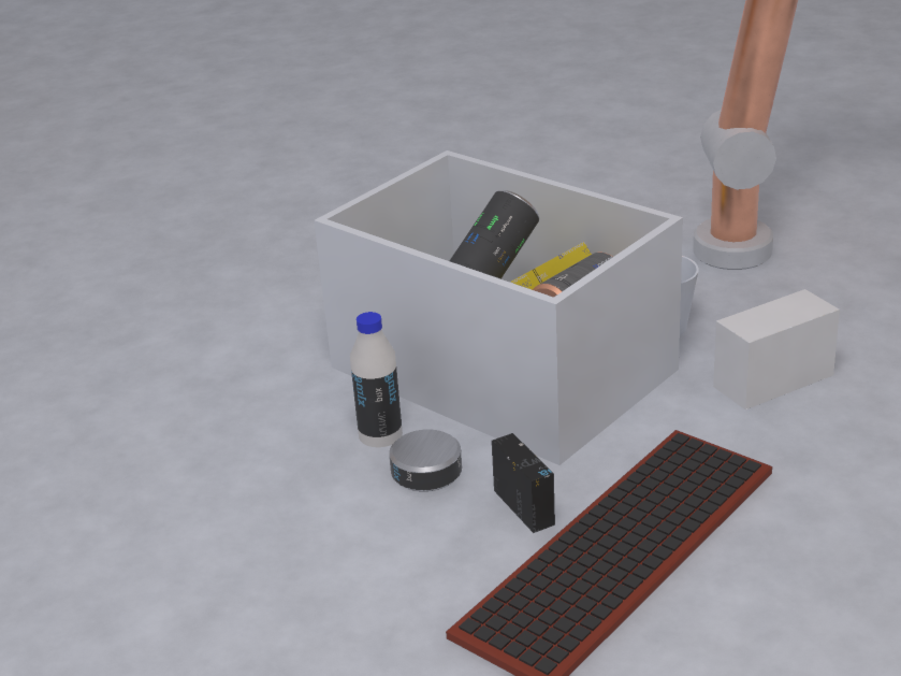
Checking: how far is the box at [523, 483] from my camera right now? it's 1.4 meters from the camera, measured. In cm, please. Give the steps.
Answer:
Distance from the camera ≈ 140.0 cm (as stated)
No estimate is needed, so the answer is 140.0 cm.
